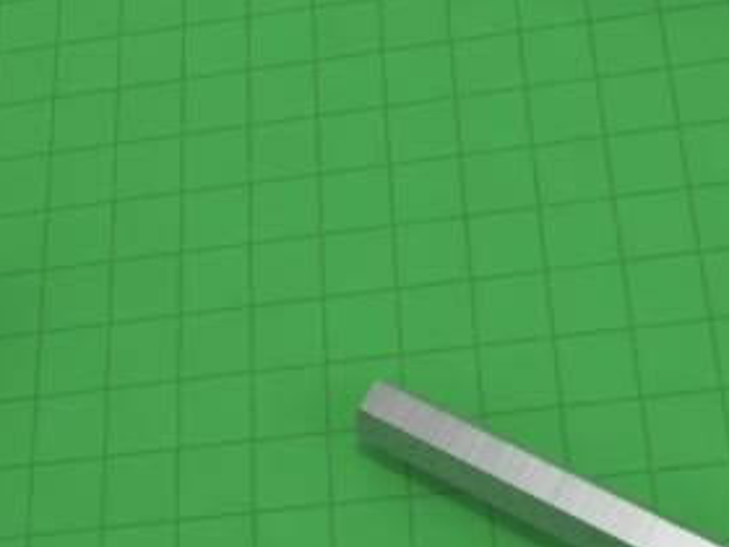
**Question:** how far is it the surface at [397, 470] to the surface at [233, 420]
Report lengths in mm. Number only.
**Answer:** 22

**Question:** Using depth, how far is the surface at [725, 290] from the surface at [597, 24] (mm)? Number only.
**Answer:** 45

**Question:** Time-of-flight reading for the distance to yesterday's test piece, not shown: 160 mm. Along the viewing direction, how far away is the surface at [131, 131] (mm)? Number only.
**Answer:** 214

